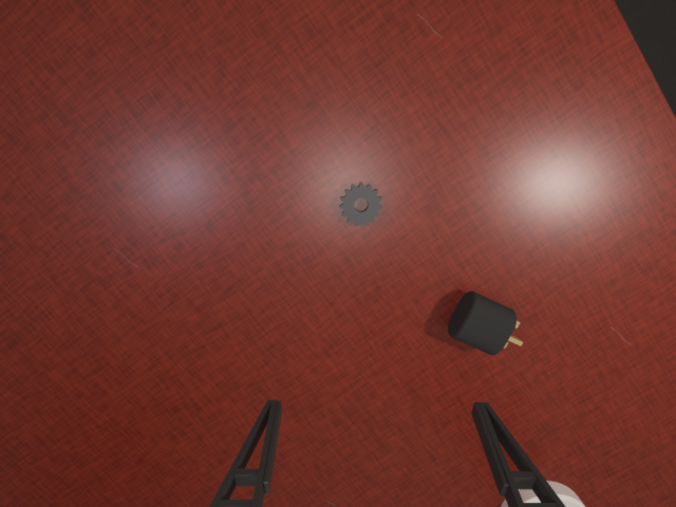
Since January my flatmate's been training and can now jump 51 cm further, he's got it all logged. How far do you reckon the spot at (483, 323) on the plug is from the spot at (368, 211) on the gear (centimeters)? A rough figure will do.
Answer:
14
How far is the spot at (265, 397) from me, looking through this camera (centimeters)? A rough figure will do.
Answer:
39
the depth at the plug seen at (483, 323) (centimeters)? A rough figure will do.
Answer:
34
